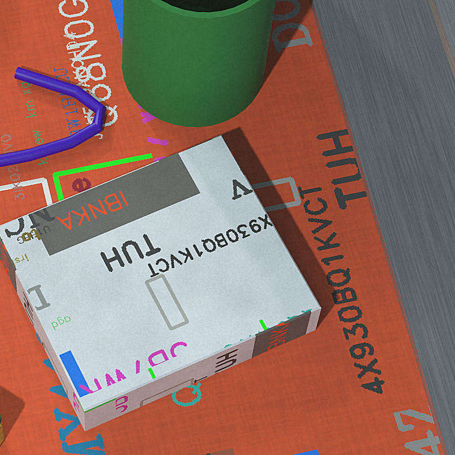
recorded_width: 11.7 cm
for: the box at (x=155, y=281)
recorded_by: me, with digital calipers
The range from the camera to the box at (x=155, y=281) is 78.3 cm.
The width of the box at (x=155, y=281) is 11.7 cm.
